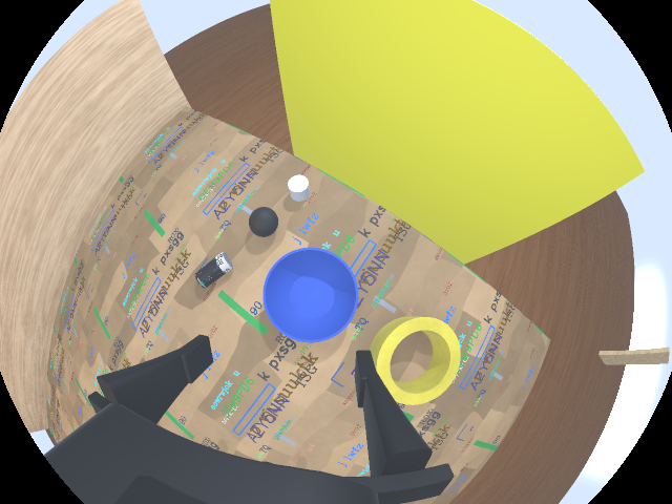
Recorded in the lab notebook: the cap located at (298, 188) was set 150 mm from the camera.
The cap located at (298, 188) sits 150 mm from the camera.
